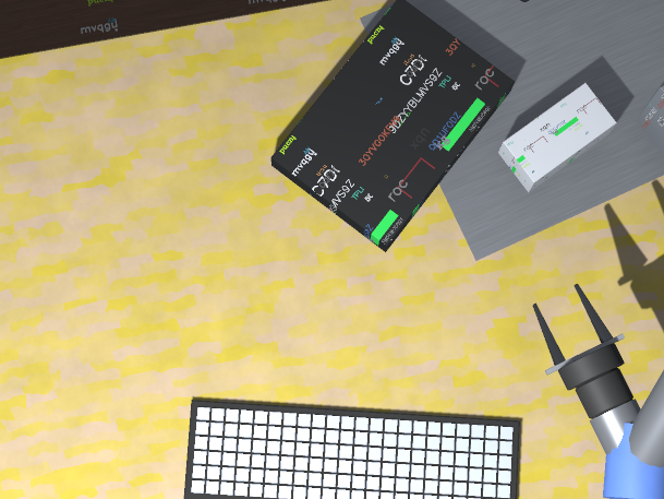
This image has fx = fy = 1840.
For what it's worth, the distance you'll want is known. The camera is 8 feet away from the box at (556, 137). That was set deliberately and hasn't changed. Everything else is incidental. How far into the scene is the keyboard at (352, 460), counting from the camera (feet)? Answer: Around 8 feet
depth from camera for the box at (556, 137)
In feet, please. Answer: 8 feet
